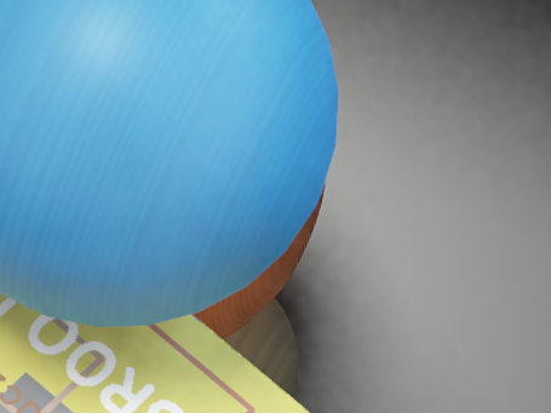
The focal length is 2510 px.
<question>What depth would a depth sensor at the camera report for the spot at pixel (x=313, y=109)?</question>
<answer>~0.376 meters</answer>
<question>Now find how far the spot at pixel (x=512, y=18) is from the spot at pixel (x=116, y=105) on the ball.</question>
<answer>~0.211 meters</answer>
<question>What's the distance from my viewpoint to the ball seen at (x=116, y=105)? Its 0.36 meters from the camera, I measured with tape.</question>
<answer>0.36 meters</answer>
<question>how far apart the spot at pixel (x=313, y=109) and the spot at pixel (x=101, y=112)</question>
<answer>~0.035 meters</answer>
